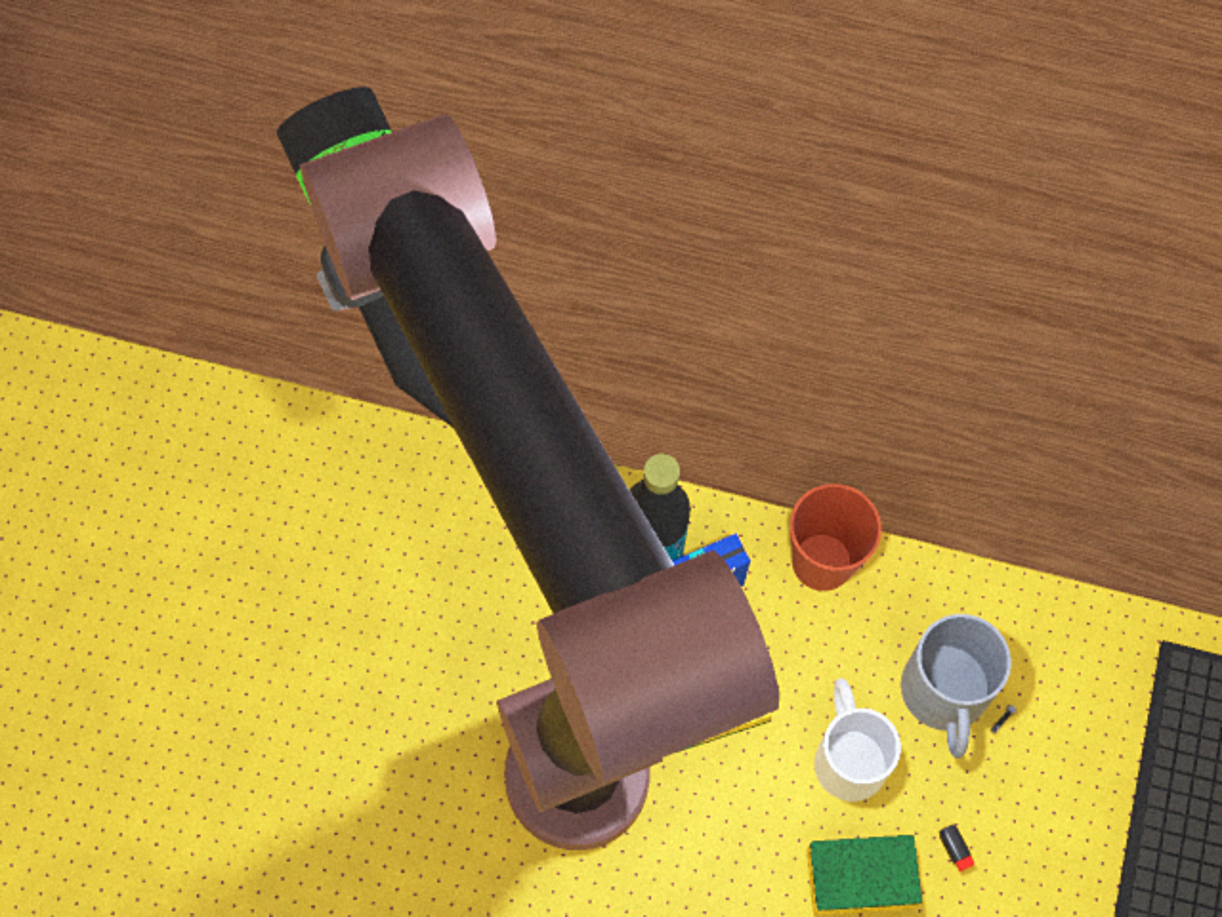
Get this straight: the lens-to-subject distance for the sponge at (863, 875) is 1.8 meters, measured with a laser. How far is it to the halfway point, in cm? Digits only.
90

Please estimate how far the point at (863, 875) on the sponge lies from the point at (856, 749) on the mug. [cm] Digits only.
12

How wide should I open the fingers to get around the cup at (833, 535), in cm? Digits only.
9

